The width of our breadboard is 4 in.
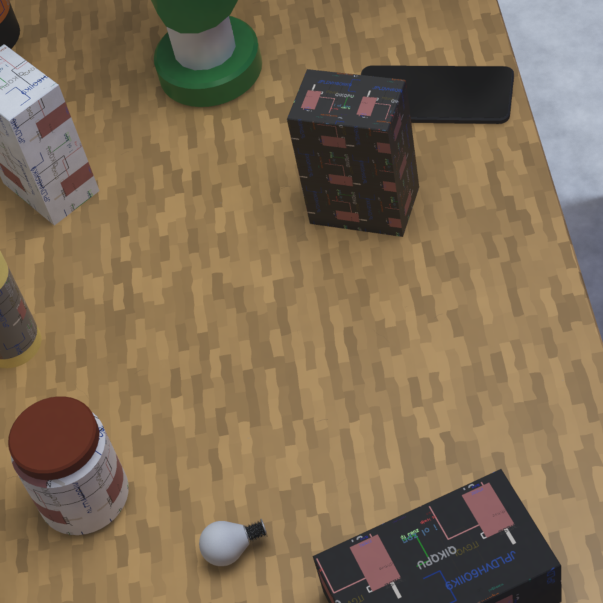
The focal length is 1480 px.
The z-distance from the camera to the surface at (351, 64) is 63 in.
